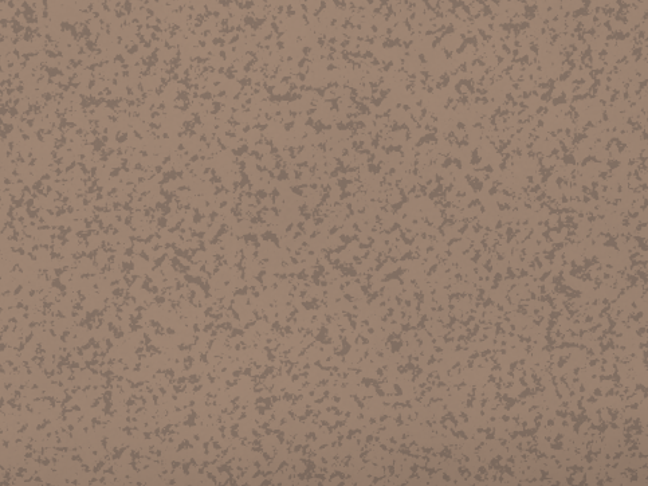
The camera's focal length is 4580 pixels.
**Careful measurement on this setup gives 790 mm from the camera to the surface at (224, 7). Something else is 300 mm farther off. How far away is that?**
1090 mm.

